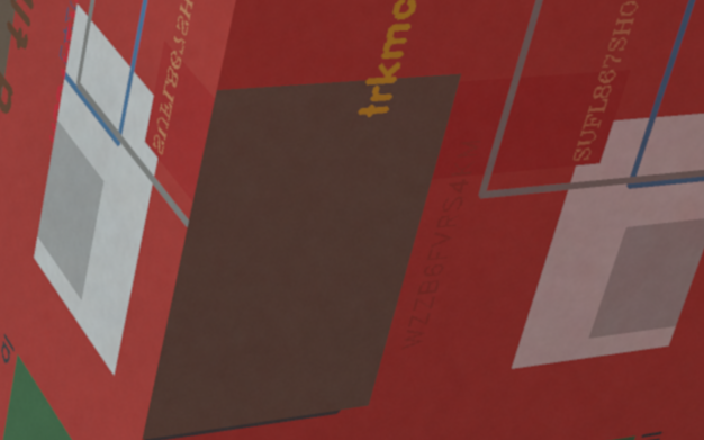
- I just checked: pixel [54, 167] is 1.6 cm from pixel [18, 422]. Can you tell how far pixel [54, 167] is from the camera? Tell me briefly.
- 11.2 cm from the camera.
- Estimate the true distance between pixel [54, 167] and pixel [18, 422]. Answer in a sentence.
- That's given as 1.6 cm.
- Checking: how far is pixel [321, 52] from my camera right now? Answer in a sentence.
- It's 9.7 cm away.
